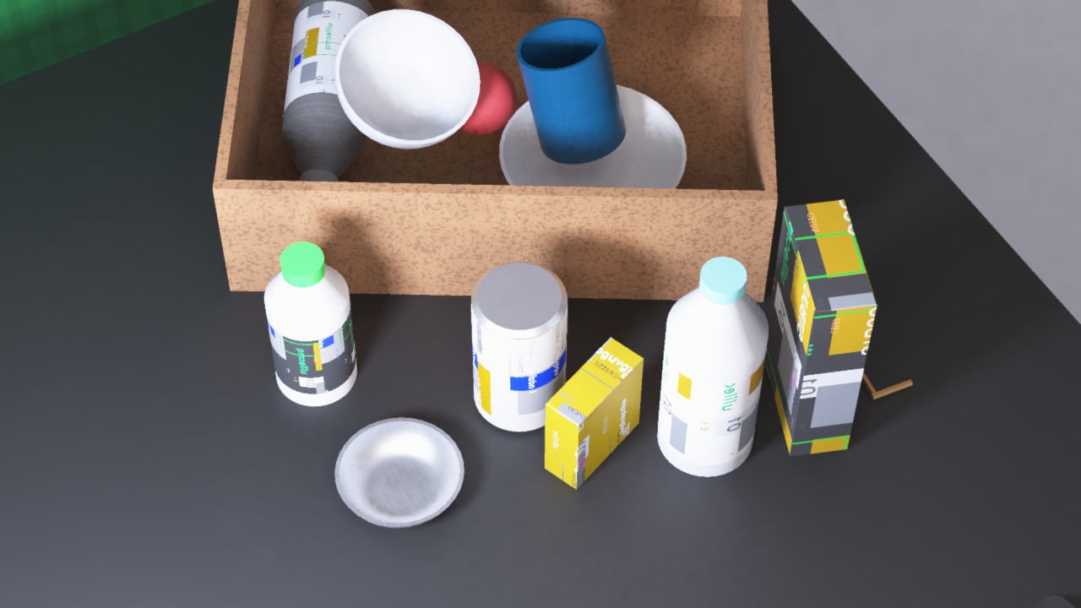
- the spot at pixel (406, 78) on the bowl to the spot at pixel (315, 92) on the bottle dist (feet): 0.2
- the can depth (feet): 5
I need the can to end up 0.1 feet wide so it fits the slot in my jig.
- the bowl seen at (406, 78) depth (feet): 5.7
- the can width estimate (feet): 0.2
